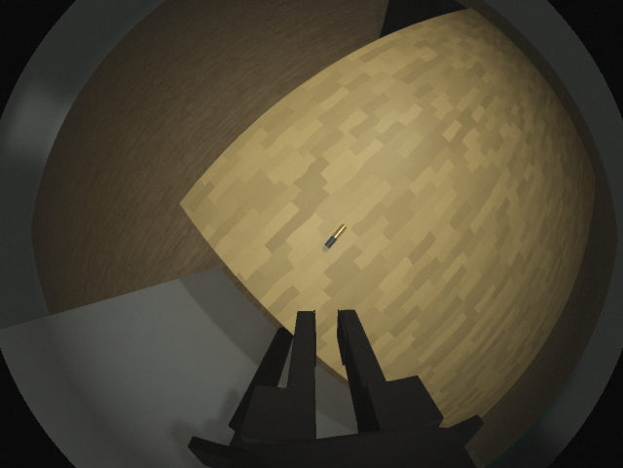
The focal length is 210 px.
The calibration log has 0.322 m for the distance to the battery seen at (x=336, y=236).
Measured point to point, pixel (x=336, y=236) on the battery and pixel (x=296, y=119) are 0.224 m apart.
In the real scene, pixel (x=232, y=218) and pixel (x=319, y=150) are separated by 0.193 m, point to point.
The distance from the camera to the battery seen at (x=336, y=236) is 0.322 m.
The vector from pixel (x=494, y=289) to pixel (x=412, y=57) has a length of 0.562 m.
